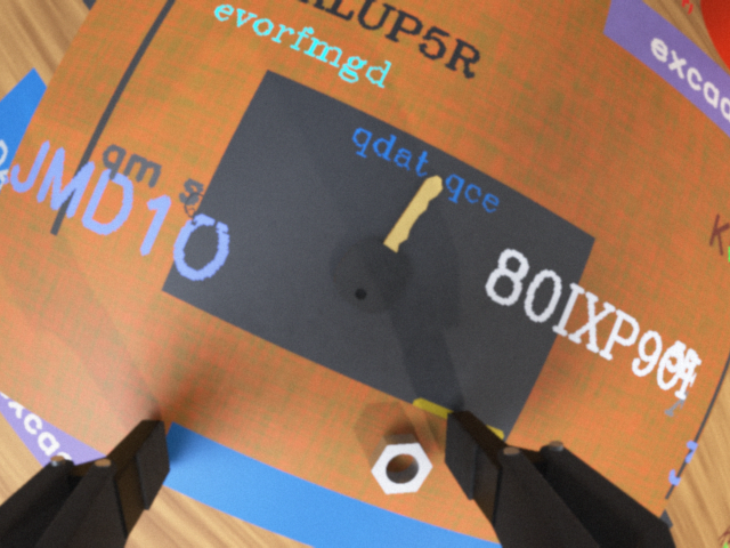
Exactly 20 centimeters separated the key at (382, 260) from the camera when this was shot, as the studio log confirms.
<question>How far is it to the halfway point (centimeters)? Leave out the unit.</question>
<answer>10</answer>
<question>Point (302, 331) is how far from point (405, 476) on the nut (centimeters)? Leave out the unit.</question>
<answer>8</answer>
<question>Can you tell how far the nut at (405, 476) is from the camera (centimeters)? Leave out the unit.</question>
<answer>20.3</answer>
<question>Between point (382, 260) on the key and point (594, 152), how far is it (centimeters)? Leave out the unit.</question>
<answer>12.2</answer>
